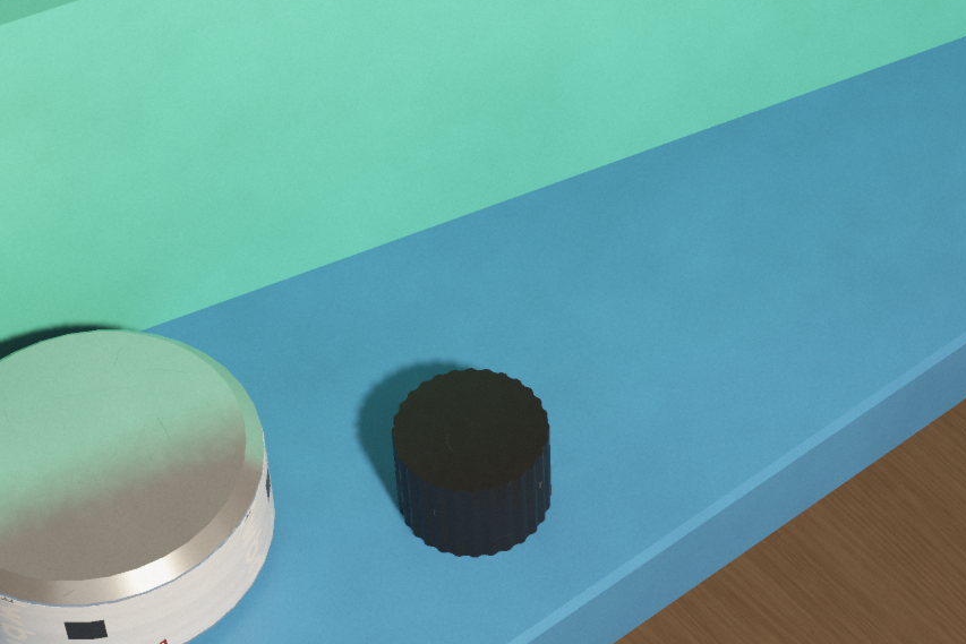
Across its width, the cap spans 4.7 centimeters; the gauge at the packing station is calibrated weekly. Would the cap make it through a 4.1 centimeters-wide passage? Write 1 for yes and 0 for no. 0
